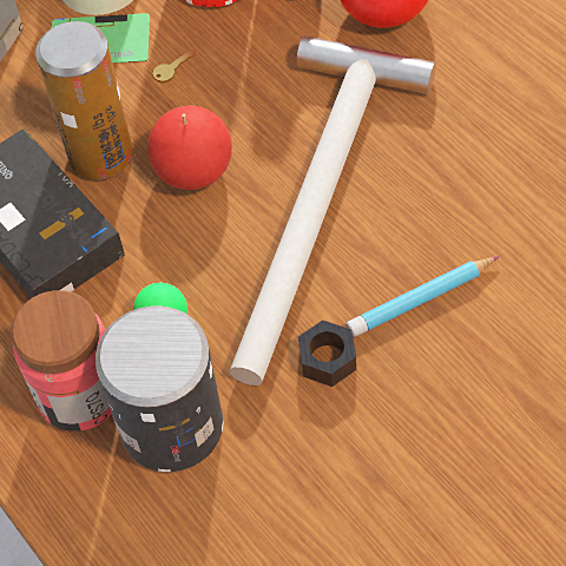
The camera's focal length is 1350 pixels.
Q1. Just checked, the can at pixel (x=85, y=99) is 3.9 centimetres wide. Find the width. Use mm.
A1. 39 mm

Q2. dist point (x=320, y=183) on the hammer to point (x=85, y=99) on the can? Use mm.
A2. 146 mm

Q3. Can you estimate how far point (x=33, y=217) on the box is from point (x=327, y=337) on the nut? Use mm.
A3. 189 mm

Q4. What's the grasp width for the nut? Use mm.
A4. 29 mm

